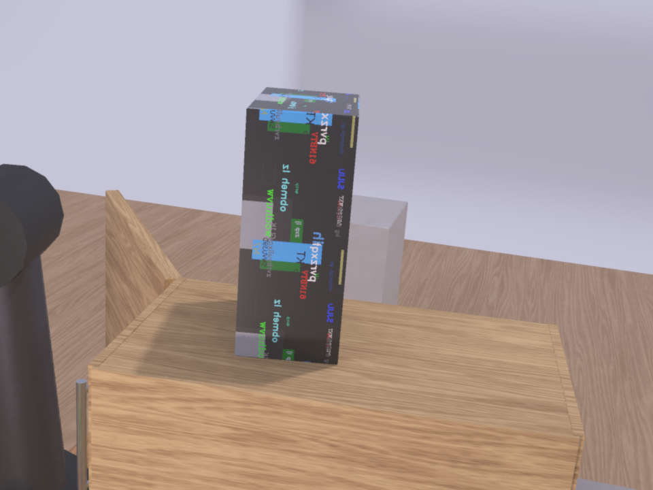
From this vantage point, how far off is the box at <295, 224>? 51 centimeters.
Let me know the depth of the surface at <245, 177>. 50 centimeters.
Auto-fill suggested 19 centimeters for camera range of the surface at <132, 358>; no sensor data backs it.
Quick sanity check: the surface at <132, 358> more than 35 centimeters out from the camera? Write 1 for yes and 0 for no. 1
